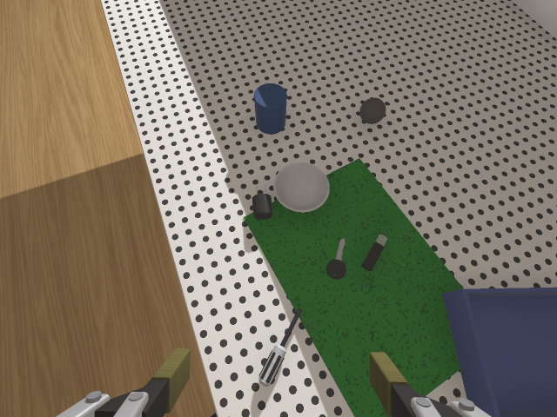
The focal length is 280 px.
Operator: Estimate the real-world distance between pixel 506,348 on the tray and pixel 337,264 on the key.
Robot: 232 millimeters
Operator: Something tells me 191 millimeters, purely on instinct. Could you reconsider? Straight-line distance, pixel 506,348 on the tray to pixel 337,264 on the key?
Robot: 232 millimeters
